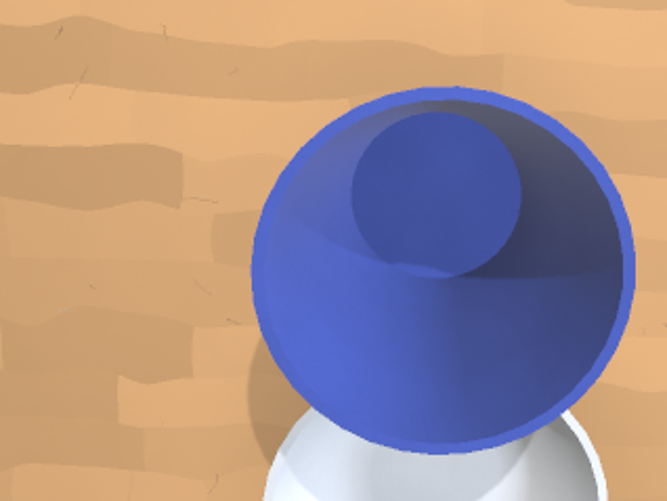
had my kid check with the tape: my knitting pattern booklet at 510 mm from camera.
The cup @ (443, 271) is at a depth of 297 mm.
